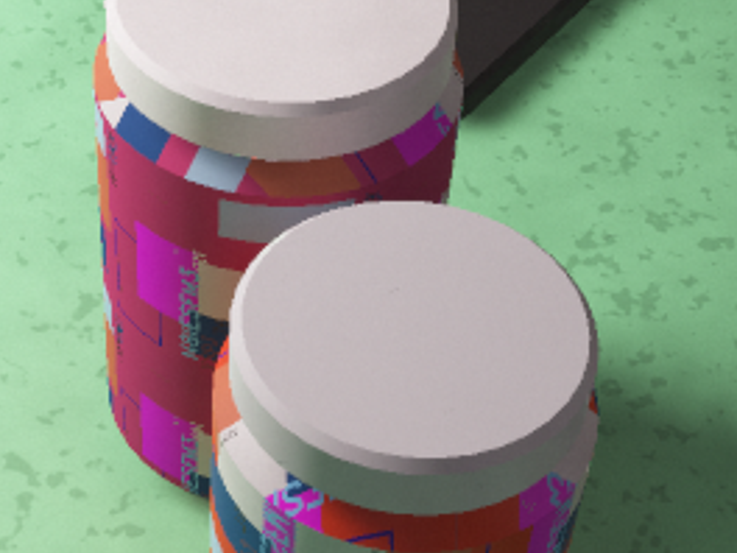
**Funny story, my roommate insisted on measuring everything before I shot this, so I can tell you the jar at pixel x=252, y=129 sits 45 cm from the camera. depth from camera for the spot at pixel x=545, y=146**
The camera is 69.7 cm from the spot at pixel x=545, y=146.

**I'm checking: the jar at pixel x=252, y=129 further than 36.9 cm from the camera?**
Yep.

